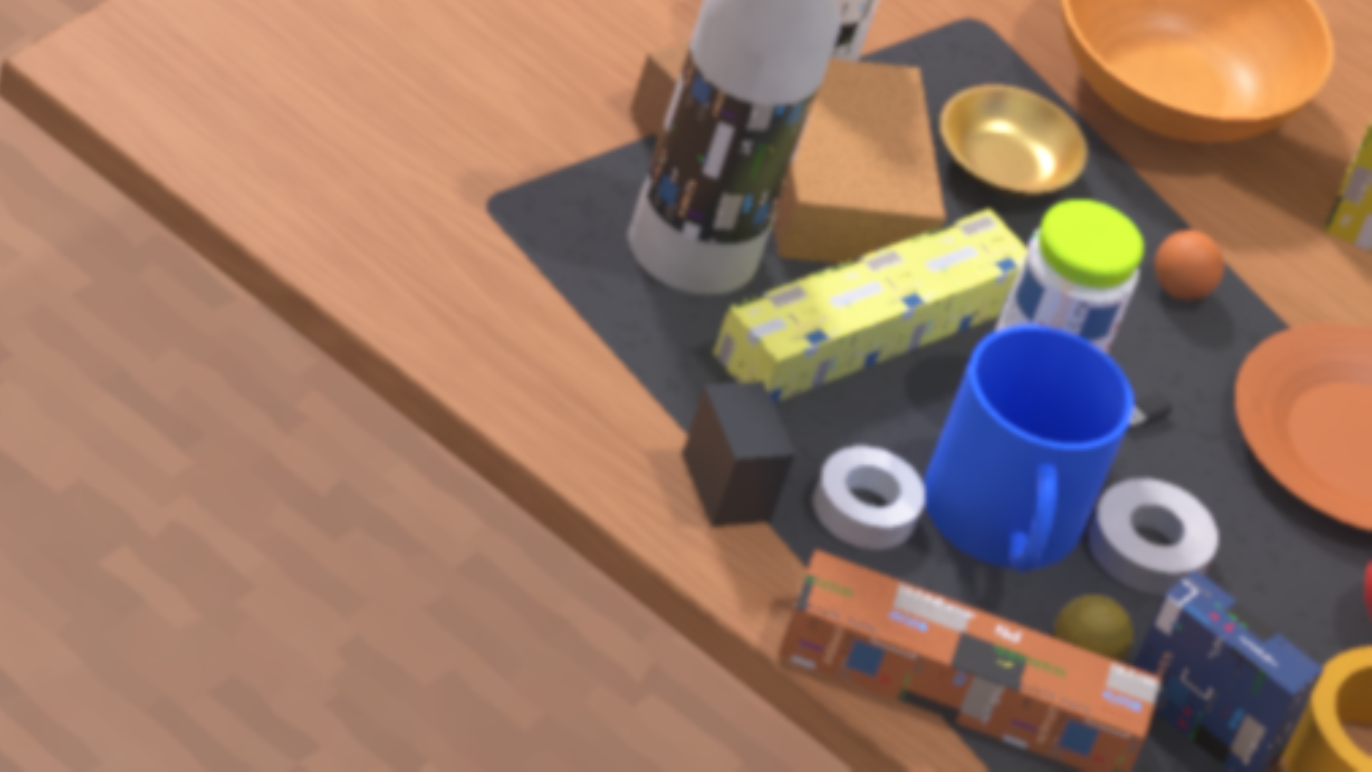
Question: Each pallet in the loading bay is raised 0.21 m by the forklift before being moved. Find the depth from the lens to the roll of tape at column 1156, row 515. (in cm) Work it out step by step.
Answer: Actual size ≈ 6.7 cm
Opposite edges: (1097, 509), (1206, 564)
Apparent size = √((1206 − 1097)² + (564 − 509)²) = 122 px
Focal length ≈ 5510 px
Distance from the camera = focal length × actual size ÷ apparent size = 5510 × 6.7 ÷ 122 = 302.6 cm
